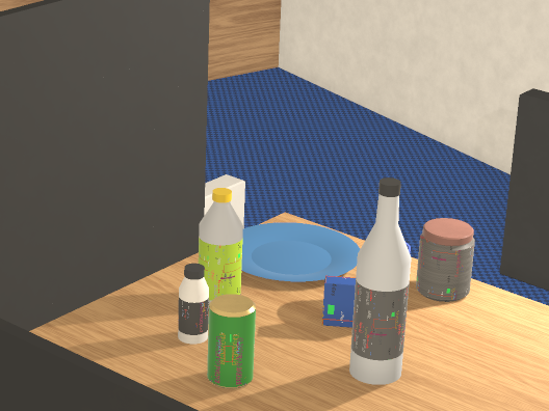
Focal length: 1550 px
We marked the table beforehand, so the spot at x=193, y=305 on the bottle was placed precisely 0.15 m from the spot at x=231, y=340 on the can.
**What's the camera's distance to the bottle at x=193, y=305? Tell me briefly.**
Depth: 2.36 m.

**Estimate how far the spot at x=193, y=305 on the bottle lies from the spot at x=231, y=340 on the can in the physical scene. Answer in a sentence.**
It comes to 0.15 m.

